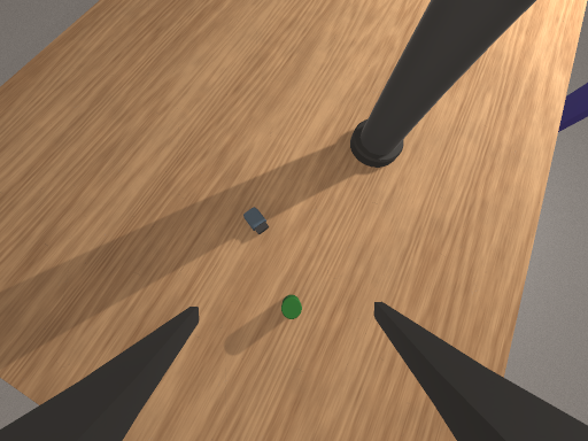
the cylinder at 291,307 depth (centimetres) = 27
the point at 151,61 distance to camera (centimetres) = 42
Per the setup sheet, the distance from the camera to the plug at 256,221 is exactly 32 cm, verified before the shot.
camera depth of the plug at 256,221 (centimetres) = 32
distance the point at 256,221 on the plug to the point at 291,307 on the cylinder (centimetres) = 13
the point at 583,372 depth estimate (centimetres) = 105
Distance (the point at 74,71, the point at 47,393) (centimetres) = 53
